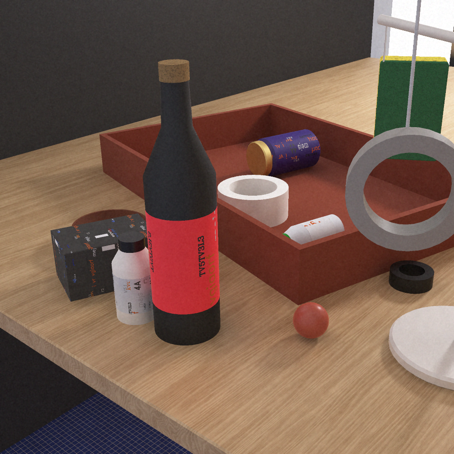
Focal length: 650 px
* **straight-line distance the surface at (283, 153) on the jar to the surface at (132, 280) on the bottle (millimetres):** 518
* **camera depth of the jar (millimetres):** 1171
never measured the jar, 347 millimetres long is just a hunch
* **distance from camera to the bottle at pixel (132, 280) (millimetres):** 737
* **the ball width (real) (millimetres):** 39
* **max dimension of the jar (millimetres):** 138
